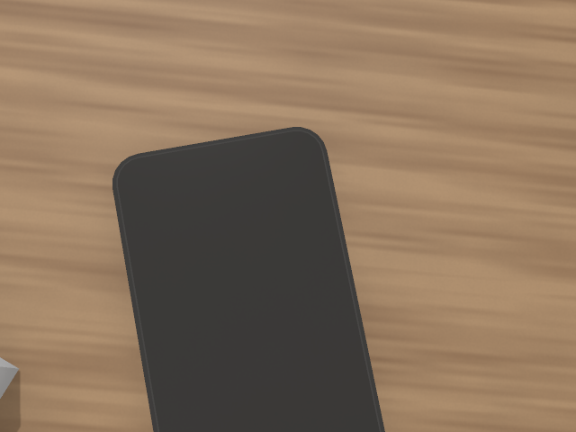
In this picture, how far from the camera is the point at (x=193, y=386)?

312 mm.

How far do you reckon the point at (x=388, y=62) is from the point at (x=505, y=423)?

130 mm.

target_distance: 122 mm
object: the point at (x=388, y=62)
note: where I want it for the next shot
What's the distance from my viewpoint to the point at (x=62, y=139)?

332 mm.

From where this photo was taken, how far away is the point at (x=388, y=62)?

345 mm.

